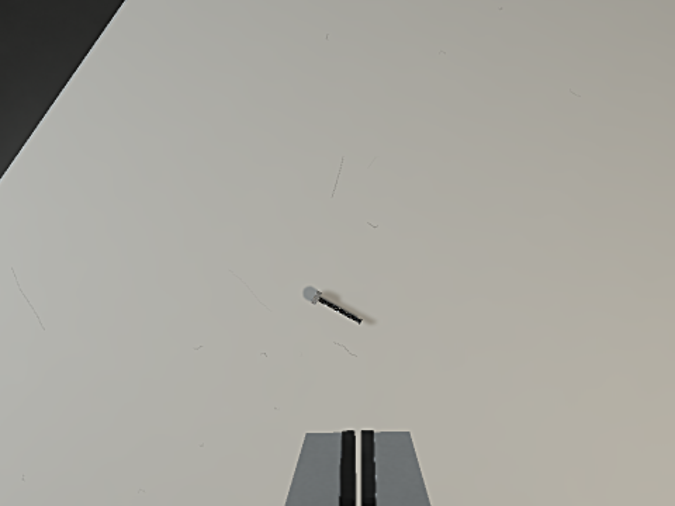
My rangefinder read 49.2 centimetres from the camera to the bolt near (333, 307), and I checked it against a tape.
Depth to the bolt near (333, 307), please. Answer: 49.2 centimetres
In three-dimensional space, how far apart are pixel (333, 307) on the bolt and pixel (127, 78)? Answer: 19.4 centimetres
